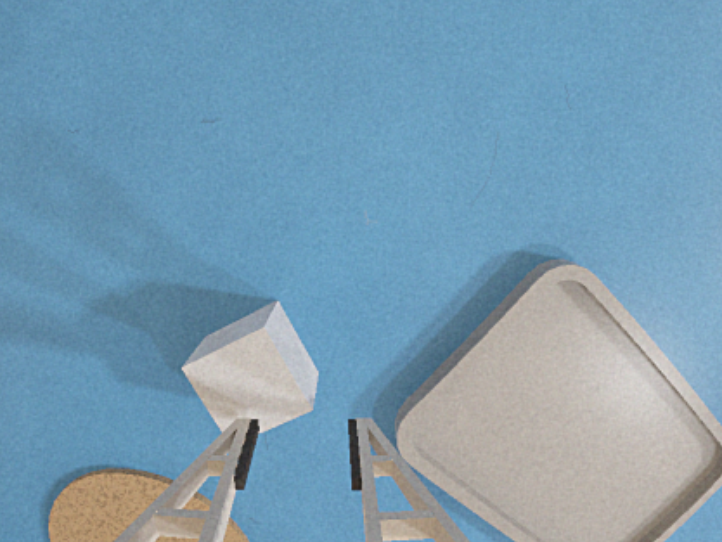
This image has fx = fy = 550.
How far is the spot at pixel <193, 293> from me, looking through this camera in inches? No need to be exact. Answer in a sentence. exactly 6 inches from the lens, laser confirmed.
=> The camera depth at the spot at pixel <193, 293> is 6 inches.
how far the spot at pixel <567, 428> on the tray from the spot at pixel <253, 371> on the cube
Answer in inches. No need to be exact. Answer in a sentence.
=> A straight line from the spot at pixel <567, 428> on the tray to the spot at pixel <253, 371> on the cube would be 4 inches long.
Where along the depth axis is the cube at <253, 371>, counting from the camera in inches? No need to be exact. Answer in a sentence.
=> The range from the camera to the cube at <253, 371> is 5 inches.
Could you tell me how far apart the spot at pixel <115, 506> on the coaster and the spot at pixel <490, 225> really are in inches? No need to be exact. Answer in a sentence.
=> Going straight from the spot at pixel <115, 506> on the coaster to the spot at pixel <490, 225> covers 6 inches.
